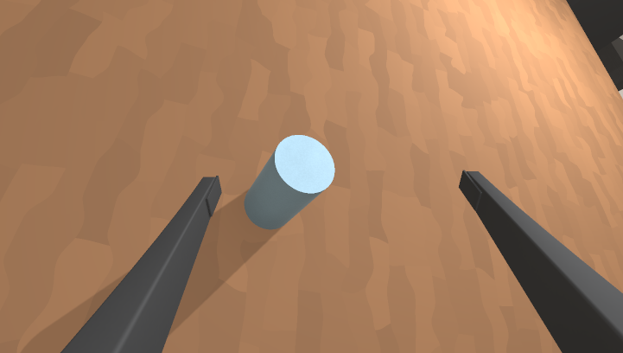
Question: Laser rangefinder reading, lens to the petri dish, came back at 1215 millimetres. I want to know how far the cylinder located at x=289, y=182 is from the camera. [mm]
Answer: It's about 158 millimetres away.

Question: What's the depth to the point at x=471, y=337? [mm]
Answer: The point at x=471, y=337 sits about 240 millimetres away.

